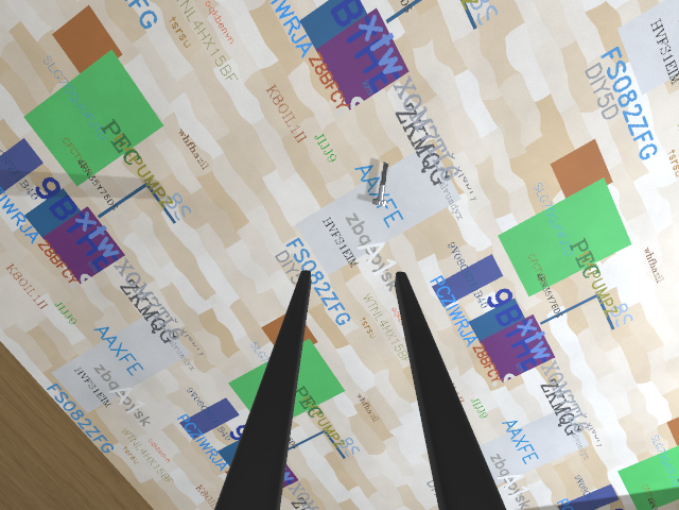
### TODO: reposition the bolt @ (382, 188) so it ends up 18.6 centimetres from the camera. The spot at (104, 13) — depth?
21.5 centimetres

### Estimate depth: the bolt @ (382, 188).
23 centimetres

